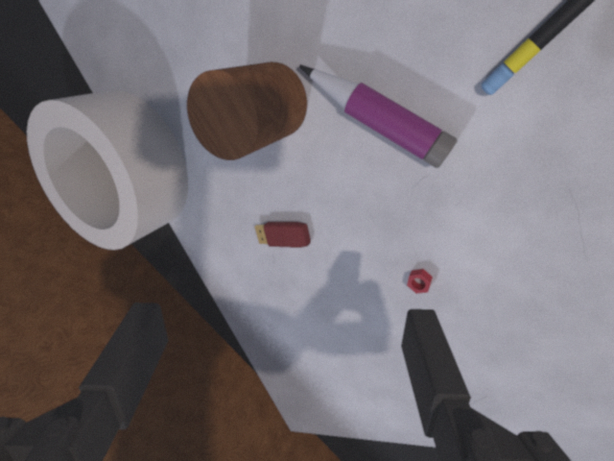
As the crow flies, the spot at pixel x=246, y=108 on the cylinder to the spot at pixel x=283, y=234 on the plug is 10 cm.
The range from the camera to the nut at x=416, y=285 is 22.6 cm.
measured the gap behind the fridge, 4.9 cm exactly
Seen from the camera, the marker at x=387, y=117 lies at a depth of 17.8 cm.
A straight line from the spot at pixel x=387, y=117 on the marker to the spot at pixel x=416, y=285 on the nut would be 10.4 cm long.
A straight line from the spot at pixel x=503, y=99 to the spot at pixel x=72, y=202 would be 30.2 cm long.
